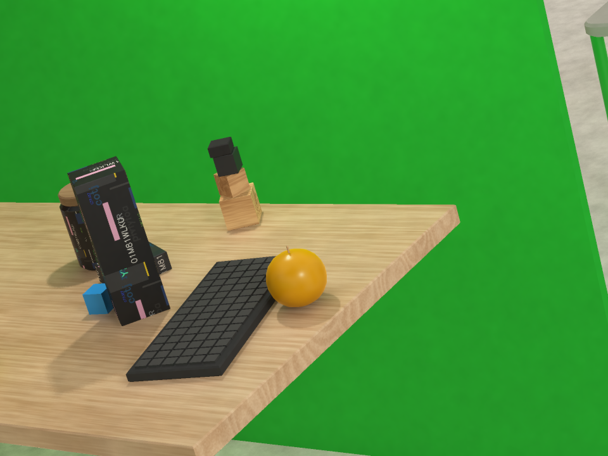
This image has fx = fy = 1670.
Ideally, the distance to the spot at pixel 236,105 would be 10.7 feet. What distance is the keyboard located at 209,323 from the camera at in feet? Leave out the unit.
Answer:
6.9
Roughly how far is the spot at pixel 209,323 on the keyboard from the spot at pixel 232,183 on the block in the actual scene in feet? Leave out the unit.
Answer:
1.2
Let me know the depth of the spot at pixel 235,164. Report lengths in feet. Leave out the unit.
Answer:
7.8
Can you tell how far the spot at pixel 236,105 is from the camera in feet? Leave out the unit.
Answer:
9.4
